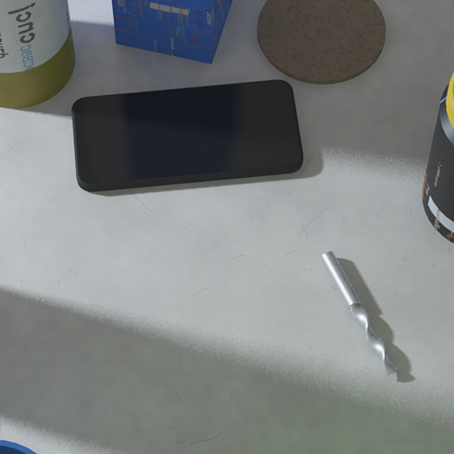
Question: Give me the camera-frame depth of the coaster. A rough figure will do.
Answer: approx. 1.05 m

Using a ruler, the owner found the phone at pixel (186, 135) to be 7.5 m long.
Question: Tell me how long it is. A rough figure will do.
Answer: 7.5 m can't be right. It looks like about 0.14 m.

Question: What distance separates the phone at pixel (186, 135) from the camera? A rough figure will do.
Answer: approx. 1.01 m

